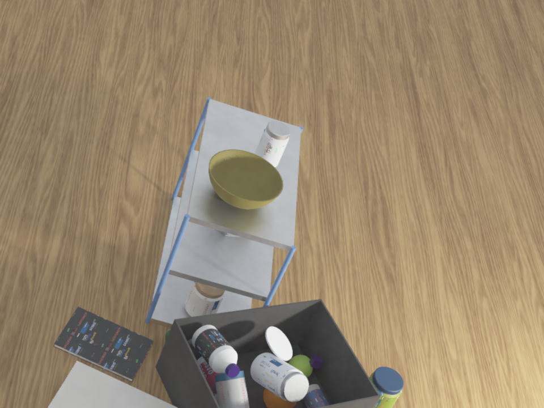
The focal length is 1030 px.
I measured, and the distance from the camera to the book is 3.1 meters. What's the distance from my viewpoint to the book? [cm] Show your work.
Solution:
Depth = 310.0 cm (from the question)
There's nothing to calculate: the depth is 310.0 cm.
